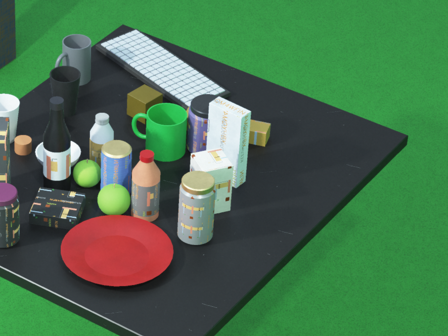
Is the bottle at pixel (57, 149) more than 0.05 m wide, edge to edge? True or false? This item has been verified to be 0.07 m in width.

True.

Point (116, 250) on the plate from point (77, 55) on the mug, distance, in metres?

0.77

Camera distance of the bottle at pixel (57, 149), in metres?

4.33

